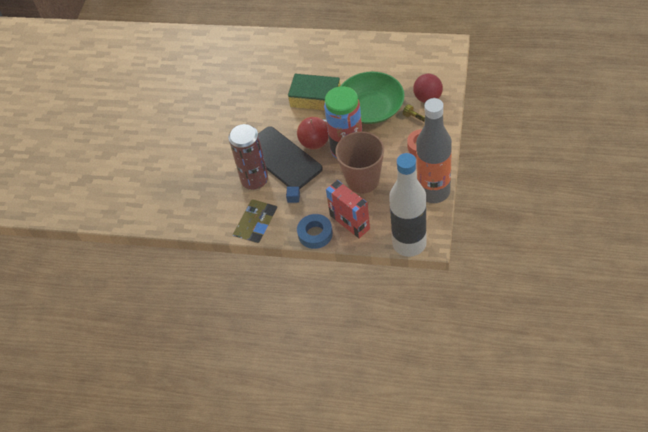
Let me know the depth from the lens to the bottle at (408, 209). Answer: 1.5 m.
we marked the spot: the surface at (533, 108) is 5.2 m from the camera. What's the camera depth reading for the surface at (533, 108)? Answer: 5.2 m.
